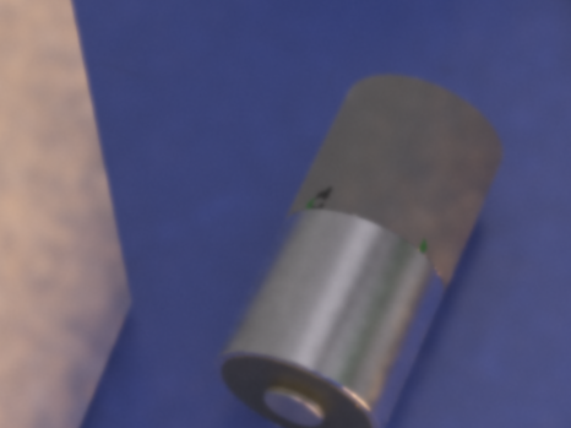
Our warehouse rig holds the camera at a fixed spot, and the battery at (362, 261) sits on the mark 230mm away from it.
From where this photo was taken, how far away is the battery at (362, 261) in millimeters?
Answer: 230mm
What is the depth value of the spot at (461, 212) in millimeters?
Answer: 241mm
